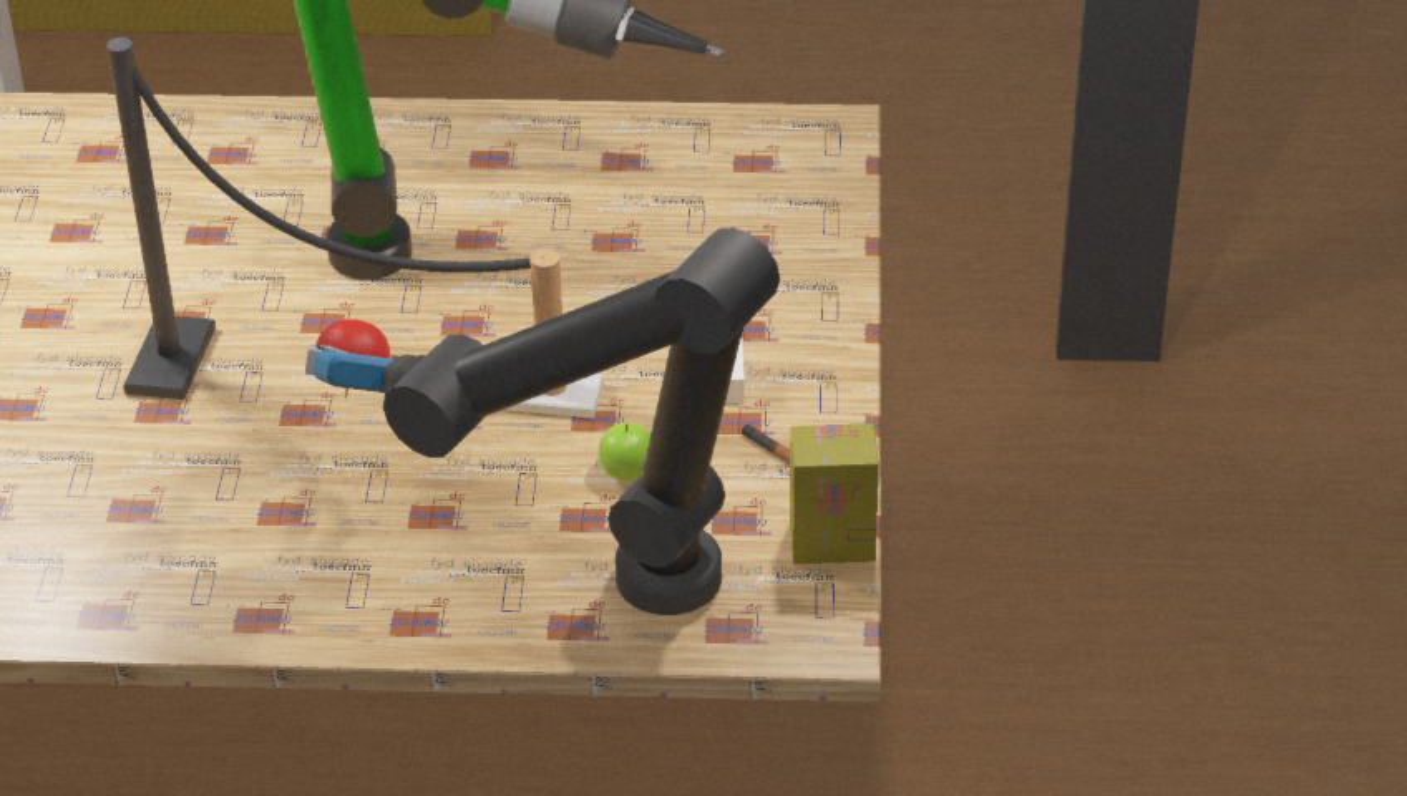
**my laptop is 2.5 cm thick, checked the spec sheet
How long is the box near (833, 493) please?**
14 cm

